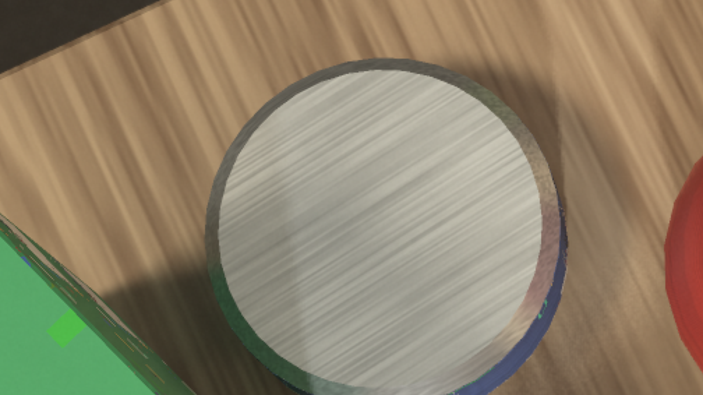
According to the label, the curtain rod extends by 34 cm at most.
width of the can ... 8.7 cm
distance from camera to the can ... 80.2 cm
